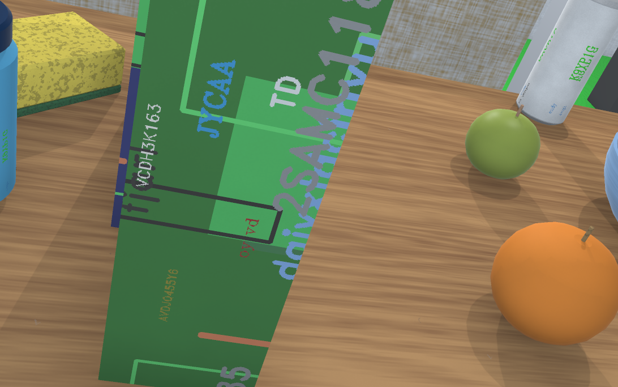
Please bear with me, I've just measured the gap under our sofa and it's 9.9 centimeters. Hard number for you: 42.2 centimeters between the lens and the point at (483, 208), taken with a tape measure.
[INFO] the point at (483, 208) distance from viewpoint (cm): 42.2
